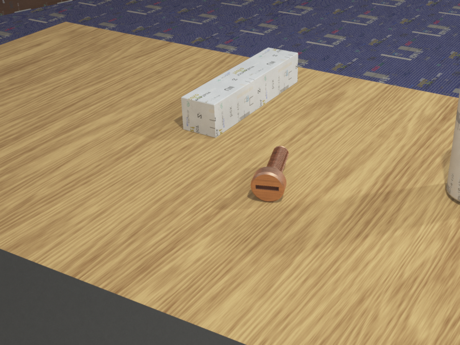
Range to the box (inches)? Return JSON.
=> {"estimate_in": 29.3}
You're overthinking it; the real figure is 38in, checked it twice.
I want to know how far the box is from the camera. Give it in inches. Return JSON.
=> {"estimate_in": 38}
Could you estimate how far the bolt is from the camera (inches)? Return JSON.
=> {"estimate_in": 30.4}
